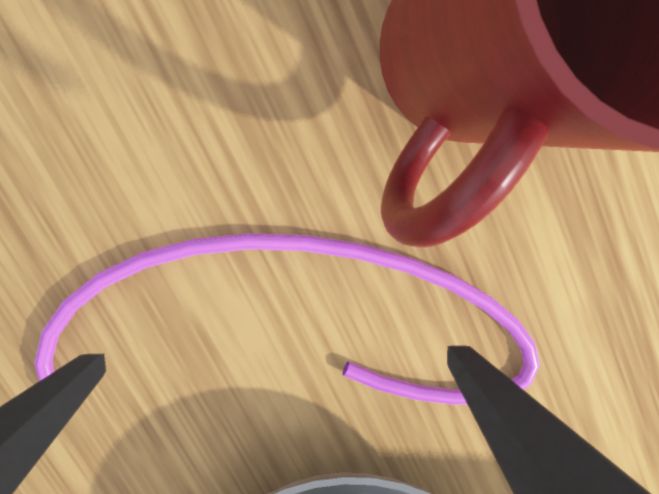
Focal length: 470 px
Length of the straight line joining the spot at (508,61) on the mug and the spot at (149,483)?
21.9 centimetres.

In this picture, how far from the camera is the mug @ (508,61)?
8.2 centimetres.

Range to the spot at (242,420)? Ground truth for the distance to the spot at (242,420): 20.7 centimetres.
20.7 centimetres.

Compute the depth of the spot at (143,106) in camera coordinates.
17.4 centimetres.

